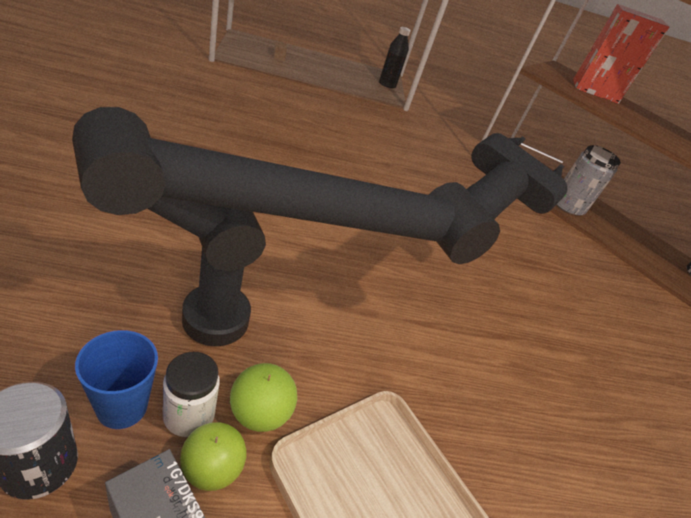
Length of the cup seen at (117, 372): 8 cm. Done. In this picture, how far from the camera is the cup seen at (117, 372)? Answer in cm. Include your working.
Real span ≈ 8.0 cm (your figure)
Edge pixels: (102, 333), (143, 417)
Span in pixels = √((143 - 102)² + (417 - 333)²) = 93 px
Focal length ≈ 490 px
Depth = focal length × real span / span in pixels = 490 × 8.0 / 93 = 42.2 cm
